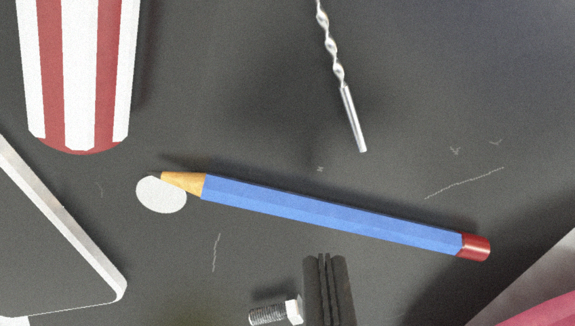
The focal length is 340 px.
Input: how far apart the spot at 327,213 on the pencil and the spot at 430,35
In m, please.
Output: About 0.067 m, straight-line.
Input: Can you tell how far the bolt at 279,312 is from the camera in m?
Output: Roughly 0.165 m from the viewpoint.
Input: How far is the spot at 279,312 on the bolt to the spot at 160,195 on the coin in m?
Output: Close to 0.083 m.
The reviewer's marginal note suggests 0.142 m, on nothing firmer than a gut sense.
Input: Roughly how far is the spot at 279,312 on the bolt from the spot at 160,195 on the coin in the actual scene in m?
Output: About 0.083 m, straight-line.
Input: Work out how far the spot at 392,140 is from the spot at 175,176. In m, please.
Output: About 0.076 m.
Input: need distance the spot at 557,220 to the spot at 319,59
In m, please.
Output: ~0.122 m
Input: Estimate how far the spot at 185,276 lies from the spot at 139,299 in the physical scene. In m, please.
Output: That's roughly 0.033 m.
